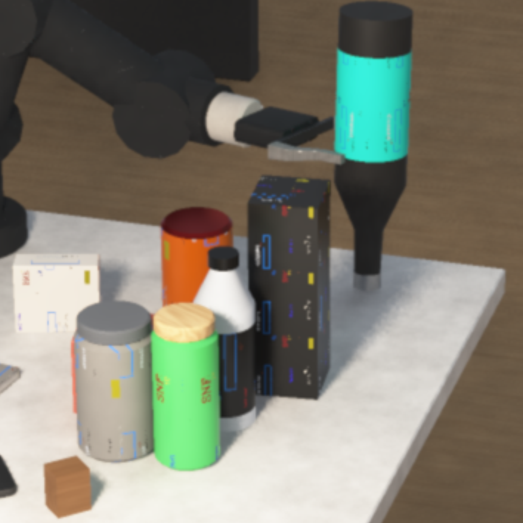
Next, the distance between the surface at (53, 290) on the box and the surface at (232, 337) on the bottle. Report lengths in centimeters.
29 centimeters

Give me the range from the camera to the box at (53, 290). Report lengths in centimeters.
297 centimeters

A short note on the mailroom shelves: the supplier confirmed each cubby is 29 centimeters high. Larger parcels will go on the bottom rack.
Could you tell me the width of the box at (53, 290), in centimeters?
9 centimeters

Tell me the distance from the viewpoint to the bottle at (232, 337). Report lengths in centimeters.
276 centimeters

